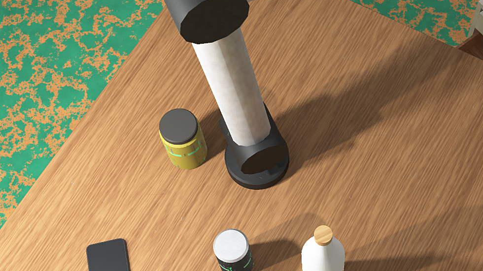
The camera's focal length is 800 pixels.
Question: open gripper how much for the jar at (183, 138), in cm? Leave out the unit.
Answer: 8

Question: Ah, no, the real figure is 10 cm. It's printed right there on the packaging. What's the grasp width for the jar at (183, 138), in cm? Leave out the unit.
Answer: 10

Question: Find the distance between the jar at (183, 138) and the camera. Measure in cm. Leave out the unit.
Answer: 198

